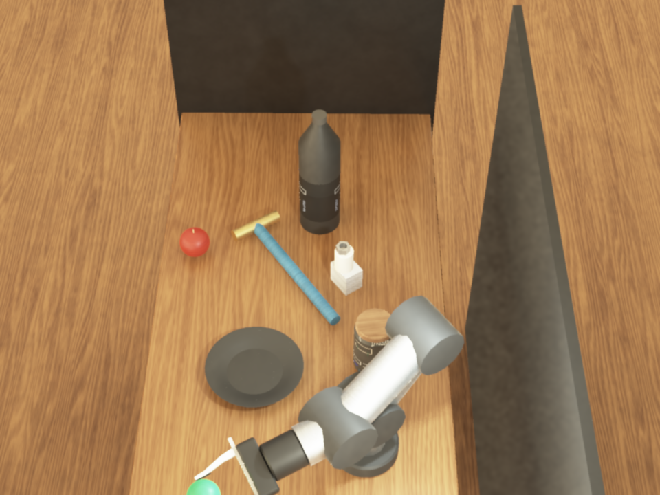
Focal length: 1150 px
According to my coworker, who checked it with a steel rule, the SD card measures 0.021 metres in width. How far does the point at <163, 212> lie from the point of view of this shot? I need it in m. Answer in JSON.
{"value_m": 3.75}

